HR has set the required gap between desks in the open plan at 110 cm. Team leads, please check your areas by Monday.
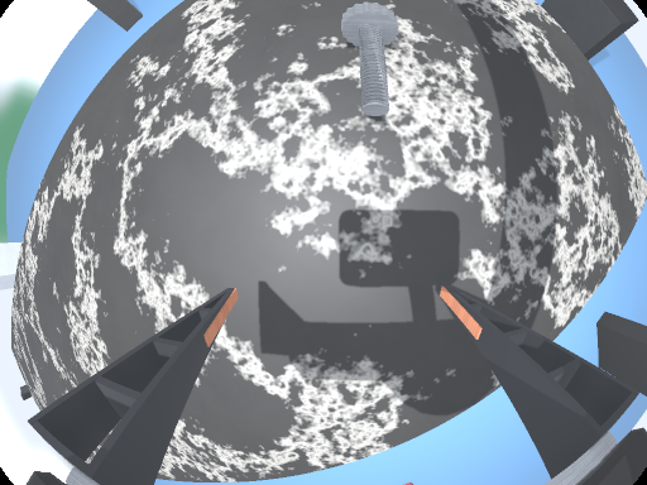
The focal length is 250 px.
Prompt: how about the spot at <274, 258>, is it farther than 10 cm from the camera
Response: Yes

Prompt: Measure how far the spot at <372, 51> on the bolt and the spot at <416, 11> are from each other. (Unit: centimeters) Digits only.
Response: 10

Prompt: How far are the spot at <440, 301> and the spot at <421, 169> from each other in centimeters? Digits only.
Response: 8

